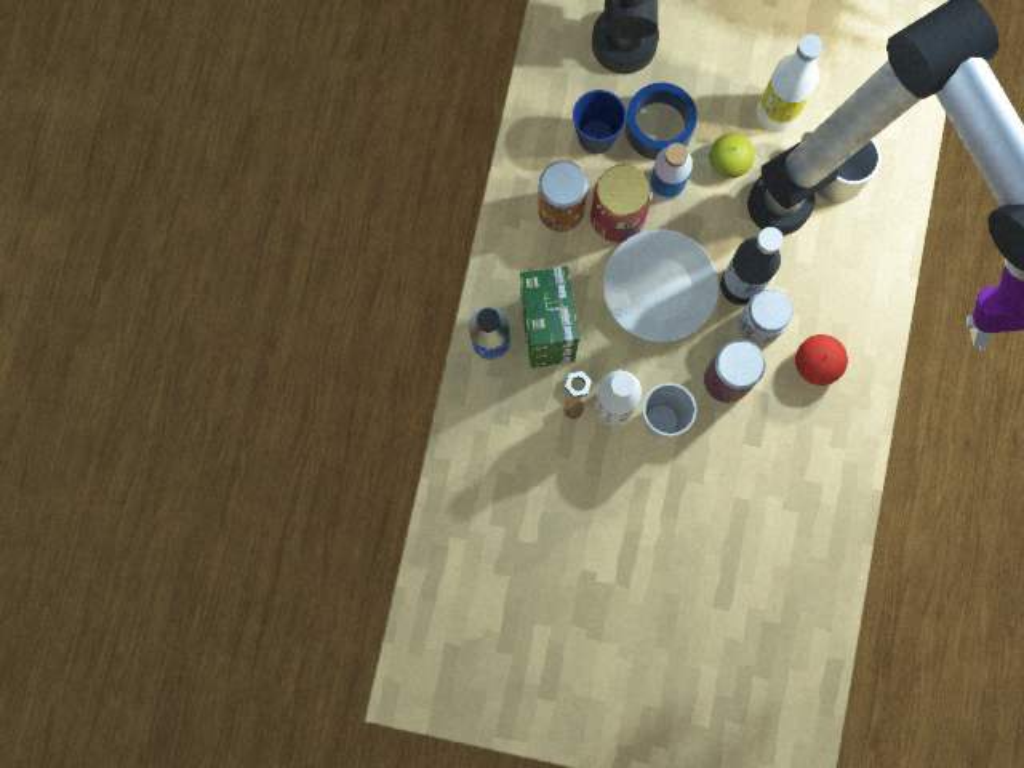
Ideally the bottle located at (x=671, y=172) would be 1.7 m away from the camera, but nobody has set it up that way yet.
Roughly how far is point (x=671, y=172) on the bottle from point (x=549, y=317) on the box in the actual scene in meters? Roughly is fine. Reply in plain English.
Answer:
Straight-line distance, point (x=671, y=172) on the bottle to point (x=549, y=317) on the box: 0.3 m.
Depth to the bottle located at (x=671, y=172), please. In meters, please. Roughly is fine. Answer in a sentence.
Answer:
Relative to the camera, the bottle located at (x=671, y=172) sits at a depth of 1.8 m.
